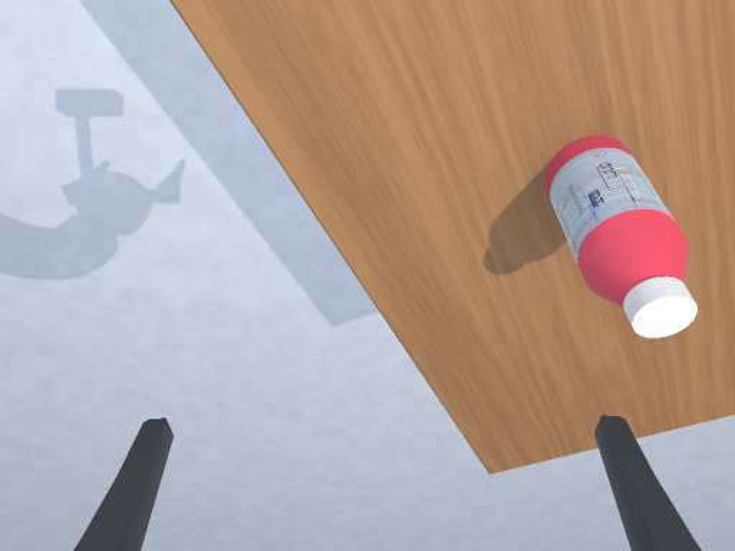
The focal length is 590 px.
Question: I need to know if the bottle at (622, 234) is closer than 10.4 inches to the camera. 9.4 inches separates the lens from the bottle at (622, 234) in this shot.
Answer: Yes

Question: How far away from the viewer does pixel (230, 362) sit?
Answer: The depth is 49.6 inches.

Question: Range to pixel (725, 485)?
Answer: The camera is 66 inches from pixel (725, 485).

